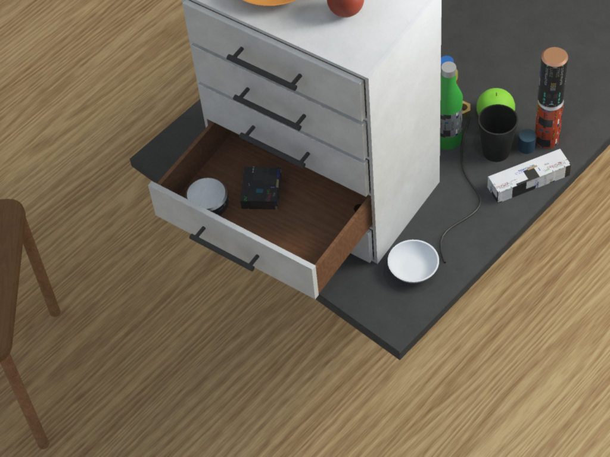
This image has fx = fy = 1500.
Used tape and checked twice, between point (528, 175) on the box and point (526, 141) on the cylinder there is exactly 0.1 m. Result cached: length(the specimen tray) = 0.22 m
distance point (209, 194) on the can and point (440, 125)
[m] Around 0.59 m.
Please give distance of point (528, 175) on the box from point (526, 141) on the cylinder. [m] 0.1 m.
